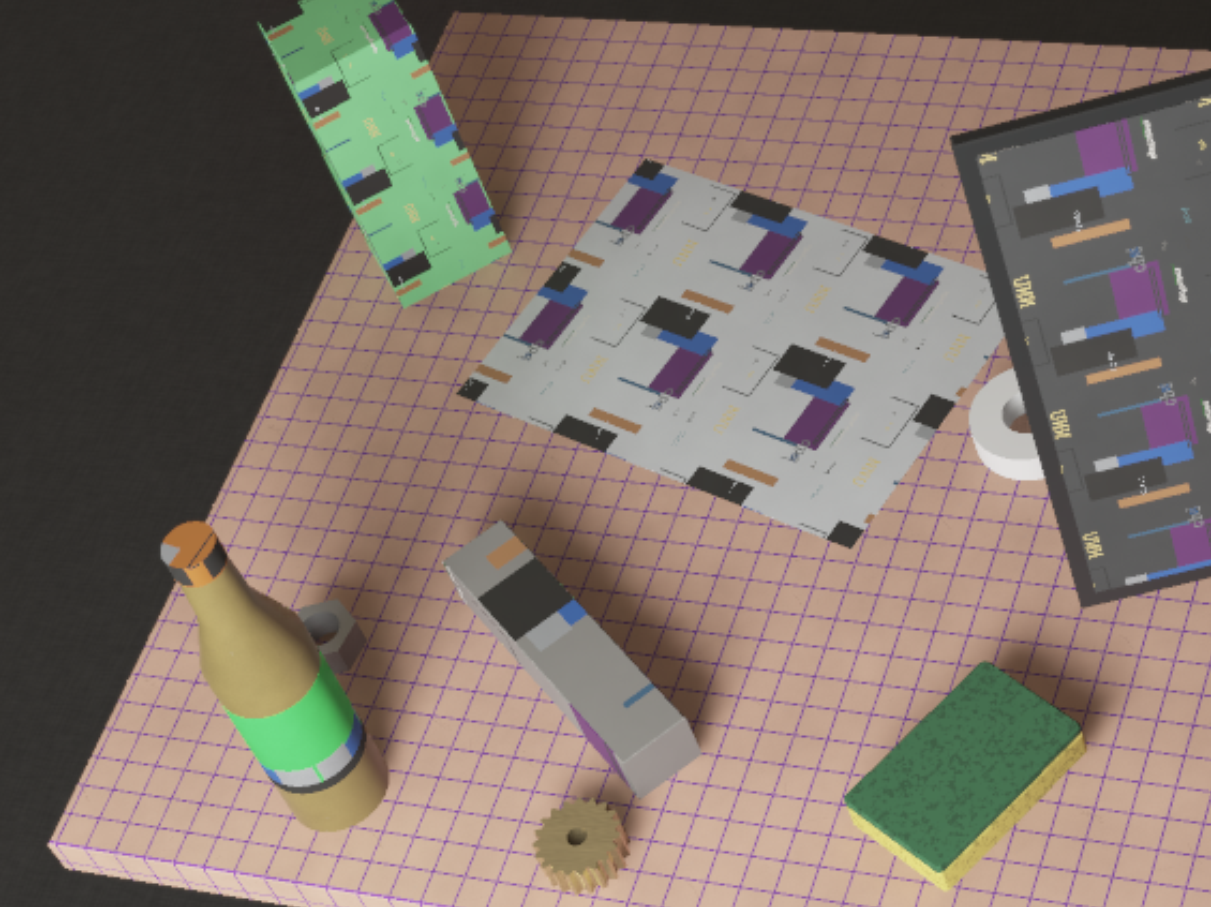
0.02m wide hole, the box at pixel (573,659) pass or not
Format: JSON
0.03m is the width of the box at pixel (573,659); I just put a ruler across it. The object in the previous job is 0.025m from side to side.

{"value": false}

